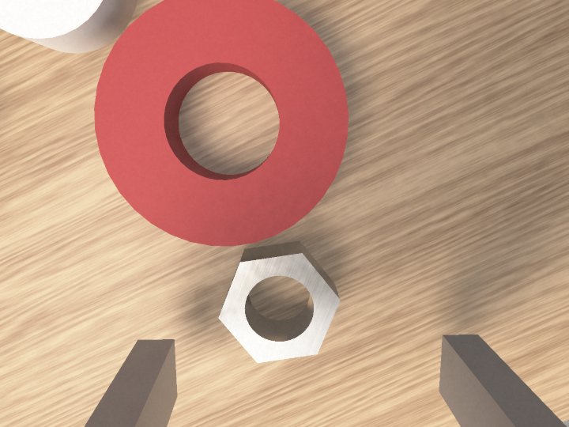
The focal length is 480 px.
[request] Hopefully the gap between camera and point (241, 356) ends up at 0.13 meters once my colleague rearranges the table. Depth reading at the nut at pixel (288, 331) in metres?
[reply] About 0.151 meters
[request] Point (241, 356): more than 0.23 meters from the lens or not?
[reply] No
